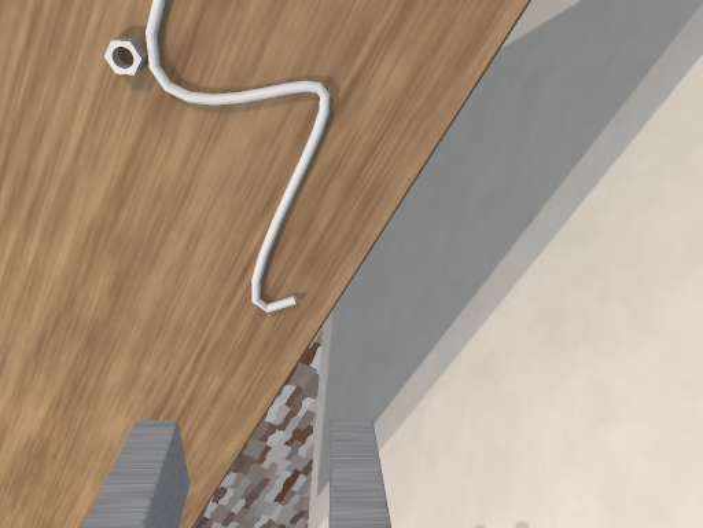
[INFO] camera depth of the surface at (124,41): 0.289 m.
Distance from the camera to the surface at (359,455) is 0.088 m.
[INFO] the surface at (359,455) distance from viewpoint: 0.088 m.
